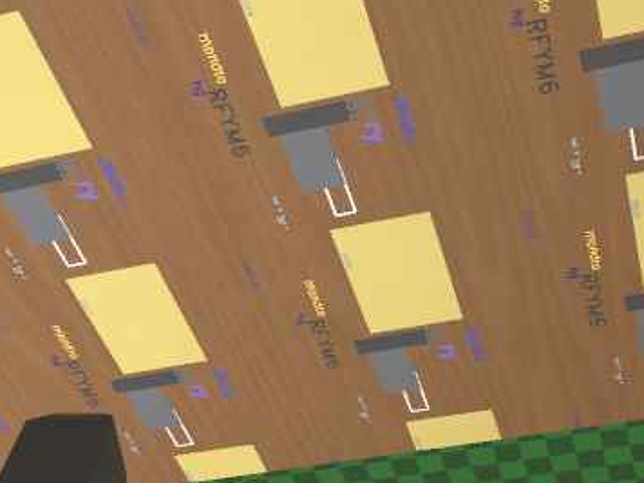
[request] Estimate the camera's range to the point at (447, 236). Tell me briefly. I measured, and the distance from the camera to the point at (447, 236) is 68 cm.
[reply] 68 cm from the camera.
